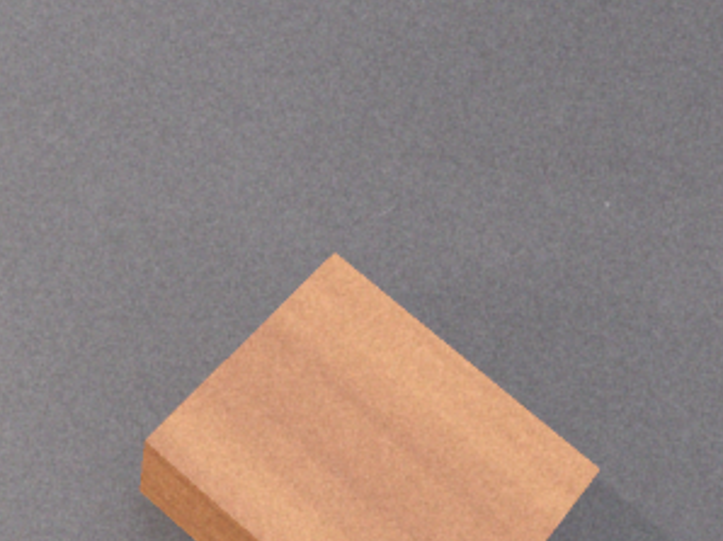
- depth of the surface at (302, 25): 0.242 metres
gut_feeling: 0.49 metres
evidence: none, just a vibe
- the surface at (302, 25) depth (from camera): 0.242 metres
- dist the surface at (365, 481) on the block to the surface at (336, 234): 0.058 metres
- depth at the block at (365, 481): 0.176 metres
